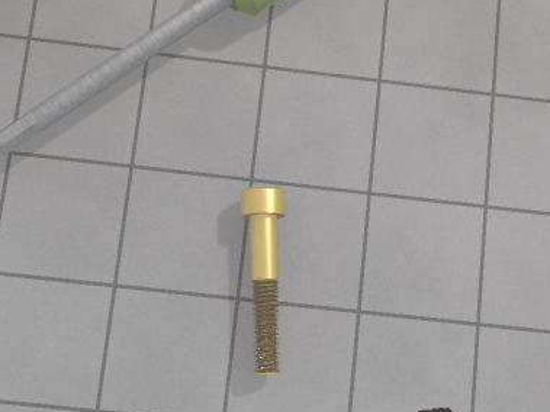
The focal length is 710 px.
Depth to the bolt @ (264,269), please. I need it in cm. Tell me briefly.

Looks like 14.5 centimetres.

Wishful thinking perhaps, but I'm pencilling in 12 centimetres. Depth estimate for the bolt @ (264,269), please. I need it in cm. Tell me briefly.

The bolt @ (264,269) sits about 14.5 centimetres away.

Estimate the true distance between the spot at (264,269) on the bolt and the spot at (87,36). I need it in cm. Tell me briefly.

About 6.6 centimetres.

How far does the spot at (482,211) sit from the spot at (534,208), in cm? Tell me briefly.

roughly 1.2 centimetres

